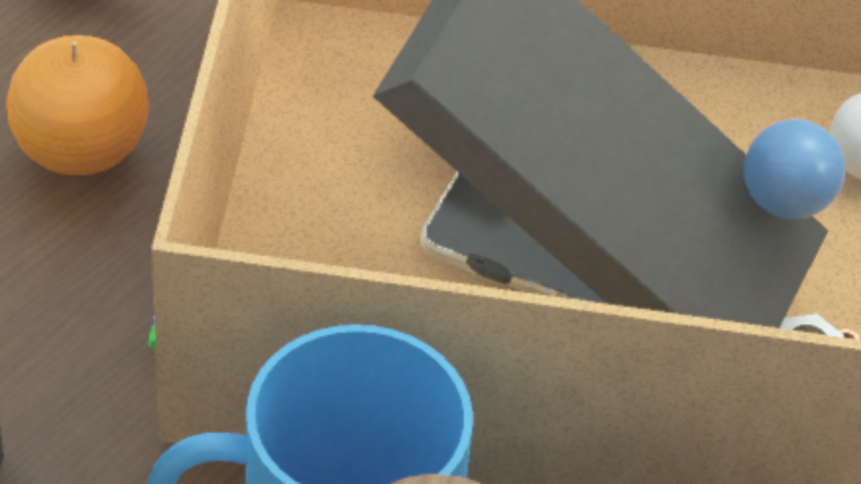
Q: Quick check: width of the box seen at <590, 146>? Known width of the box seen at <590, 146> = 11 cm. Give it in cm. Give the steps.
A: Actual span ≈ 11.0 cm (as stated)
Answer: 11.0 cm
